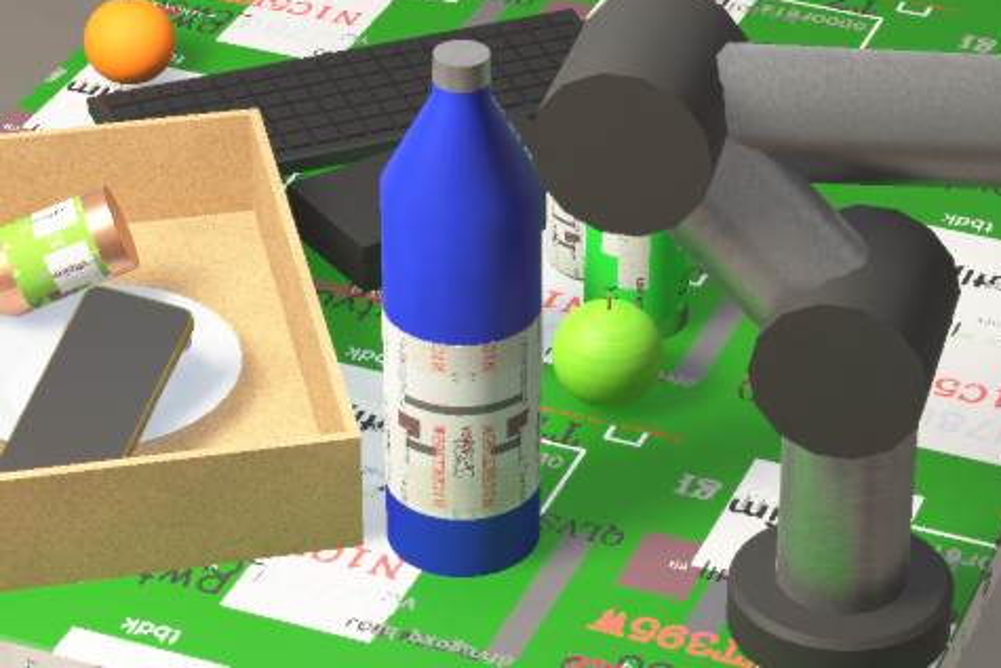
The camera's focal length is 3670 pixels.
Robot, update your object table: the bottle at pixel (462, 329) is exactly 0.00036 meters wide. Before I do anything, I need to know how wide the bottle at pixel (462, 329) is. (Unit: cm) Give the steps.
0.00036 meters can't be right, so I'll go by the picture.
Depth: about 199.6 cm
Opposite edges: (382, 308), (542, 308)
Apparent size = 542 - 382 = 160 px
Actual size = depth * apparent size / focal length = 199.6 * 160 / 3670 = 8.7 cm
